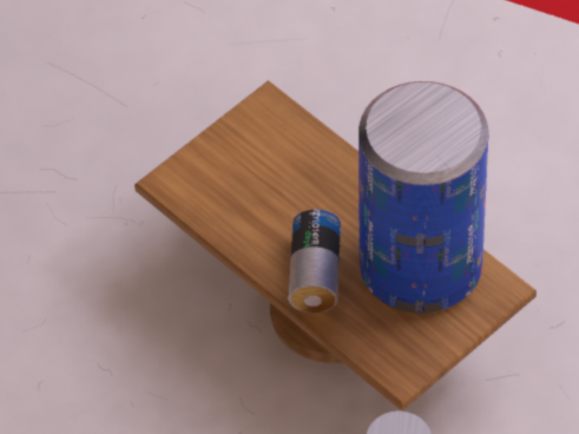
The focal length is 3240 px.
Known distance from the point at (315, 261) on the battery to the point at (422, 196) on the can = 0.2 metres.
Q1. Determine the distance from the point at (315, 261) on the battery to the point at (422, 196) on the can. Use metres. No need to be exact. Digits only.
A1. 0.2

